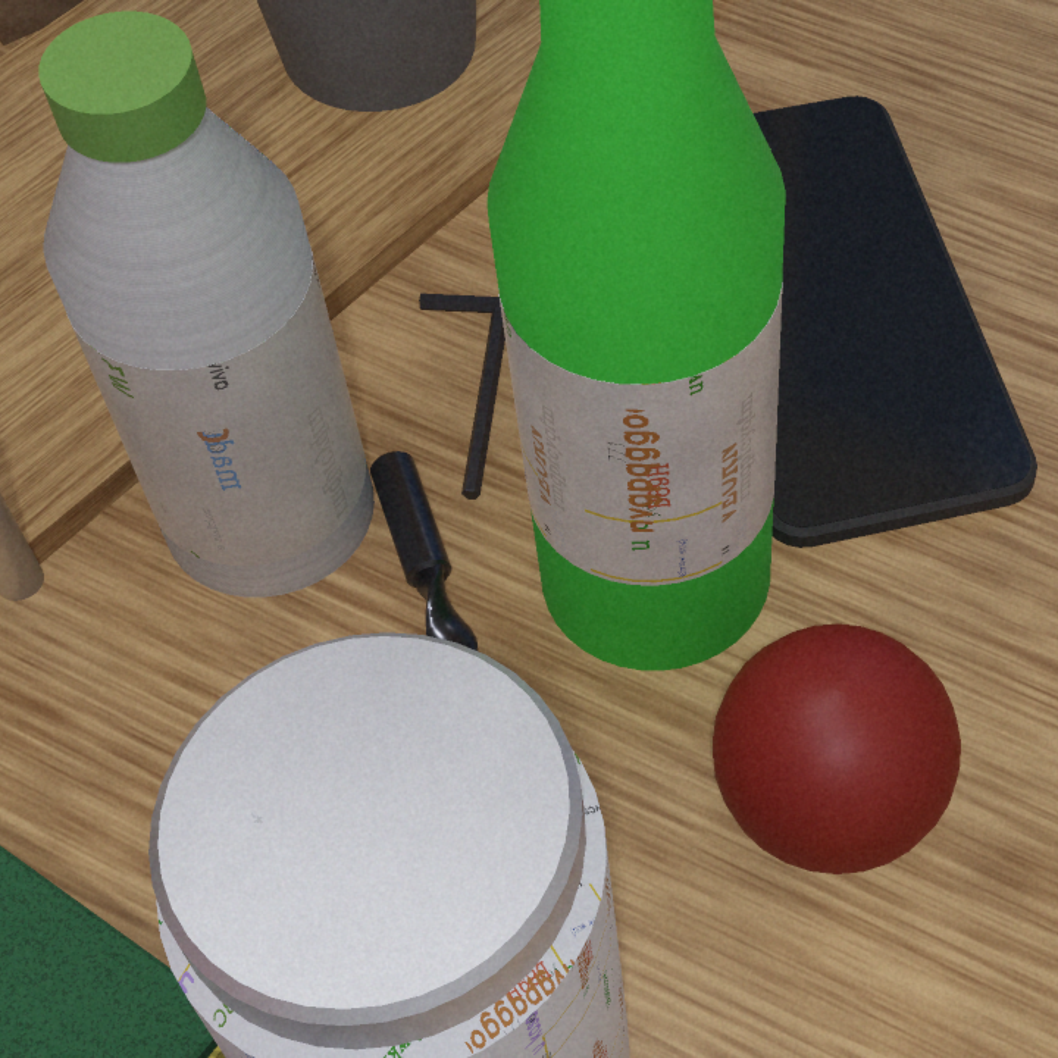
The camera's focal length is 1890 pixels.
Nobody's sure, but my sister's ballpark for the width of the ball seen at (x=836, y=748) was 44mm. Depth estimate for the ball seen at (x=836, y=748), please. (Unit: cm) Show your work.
Physical size ≈ 5.5 cm
Edges: (713, 748), (960, 748)
Size in the image = 960 - 713 = 247 px
Distance = focal length · physical size / size in the image = 1890 · 5.5 / 247 = 42.1 cm
